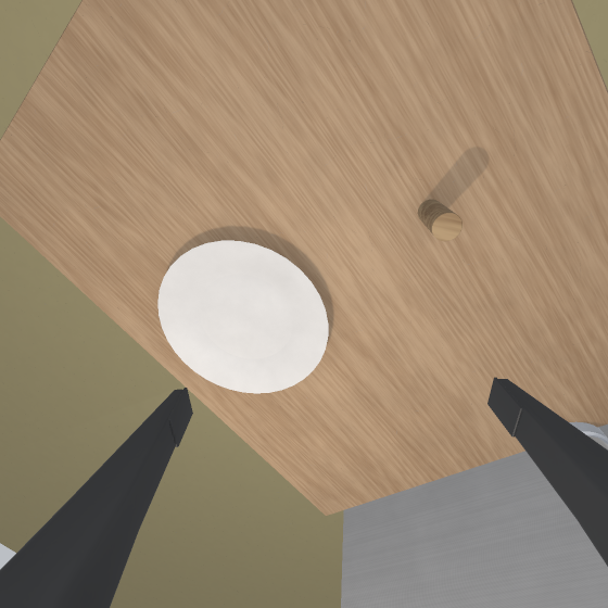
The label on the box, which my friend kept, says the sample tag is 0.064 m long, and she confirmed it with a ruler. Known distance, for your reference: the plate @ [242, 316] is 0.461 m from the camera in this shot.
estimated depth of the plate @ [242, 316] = 0.461 m
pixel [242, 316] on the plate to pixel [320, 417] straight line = 0.219 m
